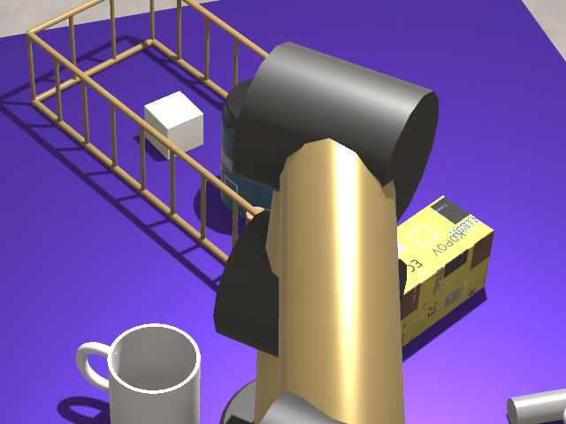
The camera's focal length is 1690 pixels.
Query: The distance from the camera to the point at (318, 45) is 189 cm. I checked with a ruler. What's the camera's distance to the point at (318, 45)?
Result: Seen from the camera, the point at (318, 45) lies at a depth of 189 cm.
